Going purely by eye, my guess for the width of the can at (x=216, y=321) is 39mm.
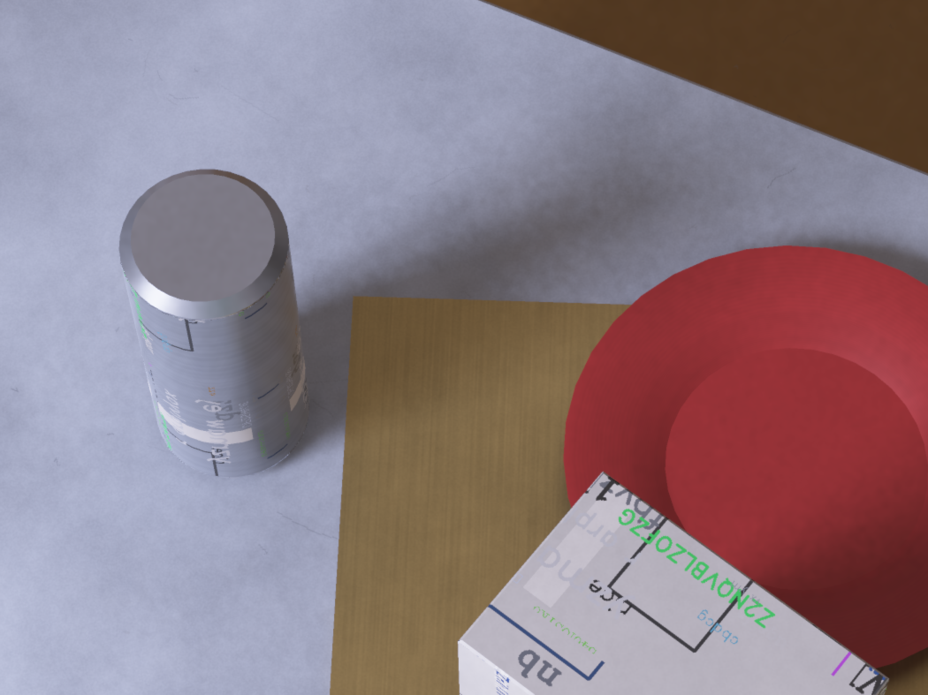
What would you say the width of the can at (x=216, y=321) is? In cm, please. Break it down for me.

Depth ≈ 105.9 cm
Endpoints: (137, 335), (297, 312)
Size in pixels = √((297 - 137)² + (335 - 312)²) = 162 px
Focal length ≈ 3300 px
Actual size = depth · size in pixels / focal length = 105.9 · 162 / 3300 = 5.2 cm
